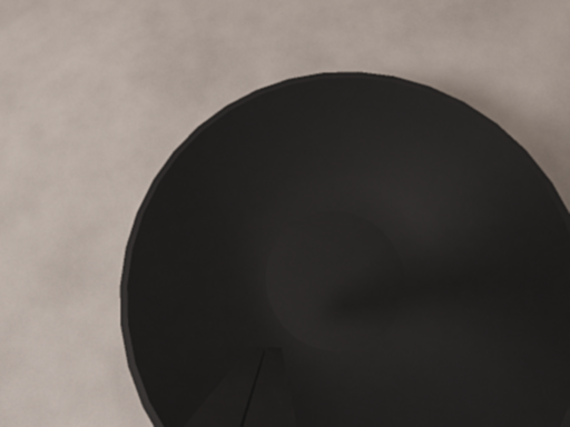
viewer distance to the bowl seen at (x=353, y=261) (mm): 167
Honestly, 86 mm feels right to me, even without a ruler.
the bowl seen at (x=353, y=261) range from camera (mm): 167
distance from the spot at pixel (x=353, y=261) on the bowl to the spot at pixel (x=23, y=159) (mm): 212
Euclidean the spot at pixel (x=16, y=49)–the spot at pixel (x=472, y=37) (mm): 302
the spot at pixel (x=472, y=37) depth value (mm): 194
